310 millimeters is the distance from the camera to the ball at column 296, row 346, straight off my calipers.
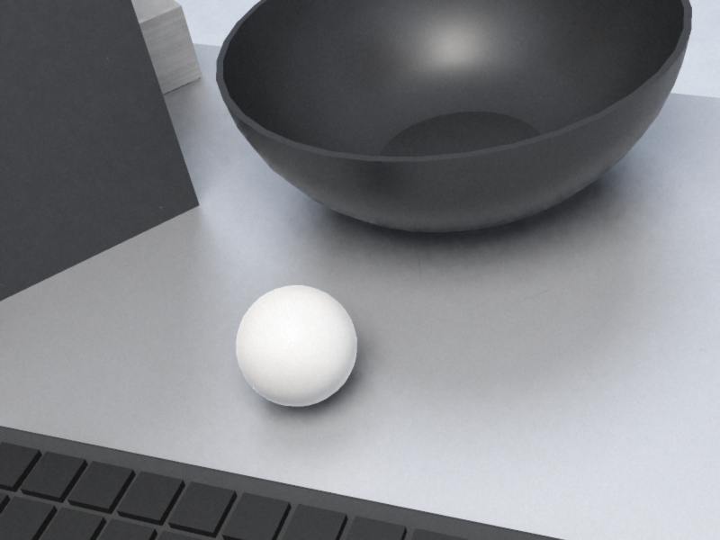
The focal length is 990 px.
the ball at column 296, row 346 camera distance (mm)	310
